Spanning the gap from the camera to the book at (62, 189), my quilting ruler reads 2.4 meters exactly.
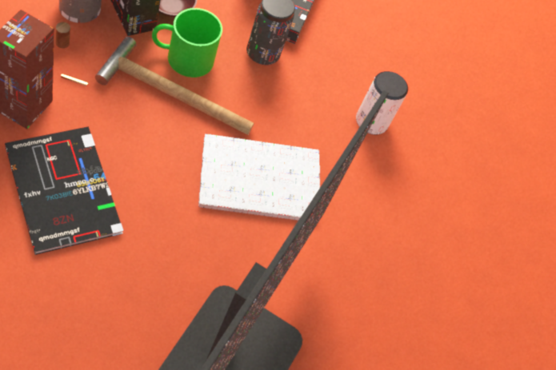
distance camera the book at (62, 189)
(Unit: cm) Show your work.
Depth: about 240.0 cm, as given
There's nothing to calculate: the depth is 240.0 cm.
